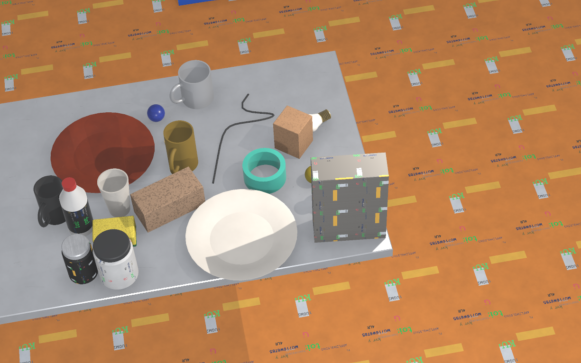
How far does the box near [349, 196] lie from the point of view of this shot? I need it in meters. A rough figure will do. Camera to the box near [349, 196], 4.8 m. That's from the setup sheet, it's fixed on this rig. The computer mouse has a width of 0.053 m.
4.8 m
